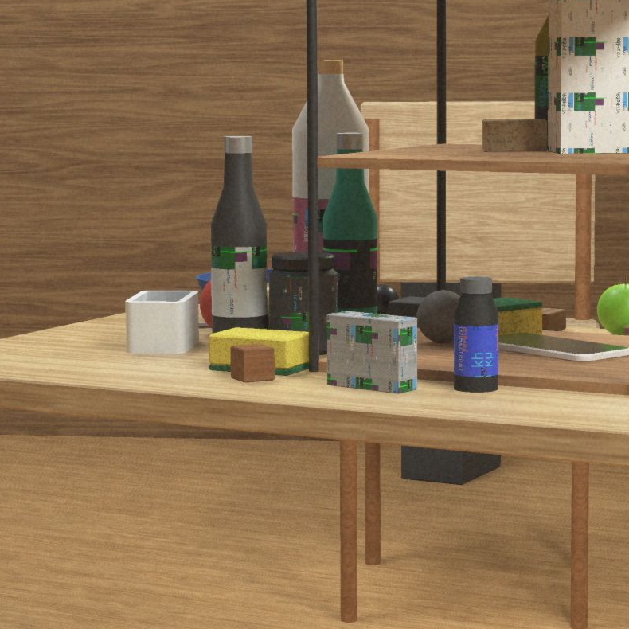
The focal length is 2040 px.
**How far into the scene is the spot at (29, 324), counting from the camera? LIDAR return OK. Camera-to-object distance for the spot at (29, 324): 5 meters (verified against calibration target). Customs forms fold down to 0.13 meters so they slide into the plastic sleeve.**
5 meters

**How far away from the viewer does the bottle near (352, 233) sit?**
2.22 meters

